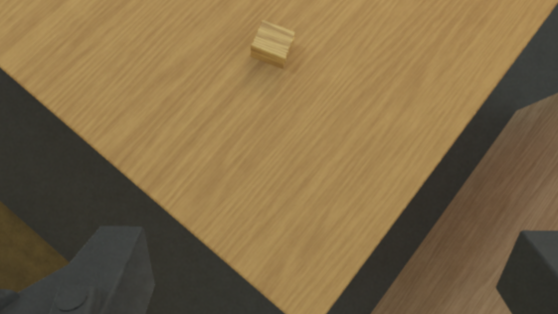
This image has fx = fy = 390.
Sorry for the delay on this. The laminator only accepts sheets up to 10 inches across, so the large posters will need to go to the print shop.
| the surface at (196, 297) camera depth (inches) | 41 |
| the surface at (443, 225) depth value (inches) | 42 |
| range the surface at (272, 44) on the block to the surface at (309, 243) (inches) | 8 |
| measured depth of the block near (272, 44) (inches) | 15 |
